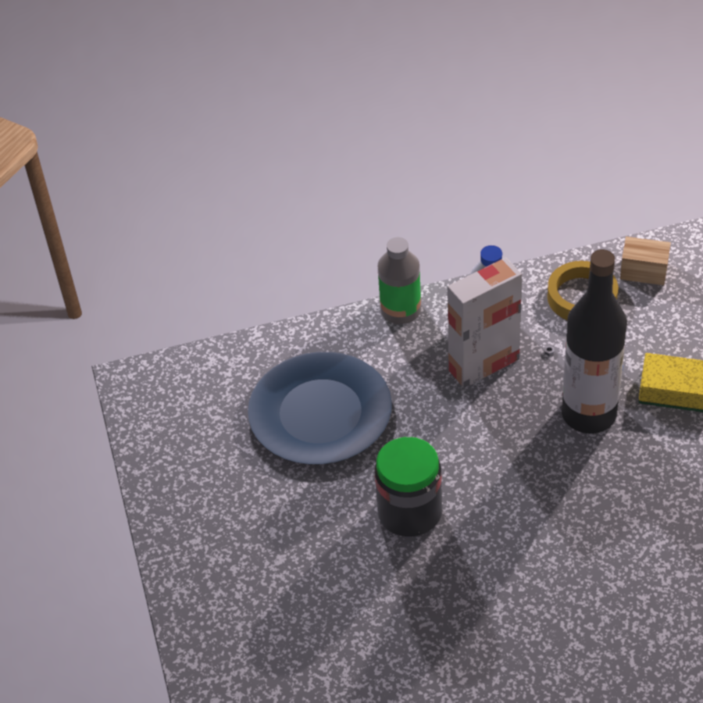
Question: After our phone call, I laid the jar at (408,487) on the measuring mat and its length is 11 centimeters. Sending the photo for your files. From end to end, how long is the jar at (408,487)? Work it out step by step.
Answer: Actual size = 11.0 cm (from the question)
So the length is 11.0 cm.
